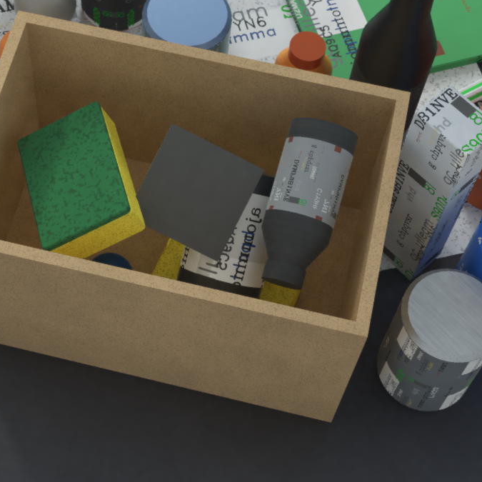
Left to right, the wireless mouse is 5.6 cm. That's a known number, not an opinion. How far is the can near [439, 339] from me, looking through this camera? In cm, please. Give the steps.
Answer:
True size ≈ 7.2 cm
Endpoints: (396, 311), (480, 368)
Size in pixels = √((480 − 396)² + (368 − 311)²) = 102 px
Focal length ≈ 1250 px
Distance from the camera = focal length × true size ÷ size in pixels = 1250 × 7.2 ÷ 102 = 88.2 cm
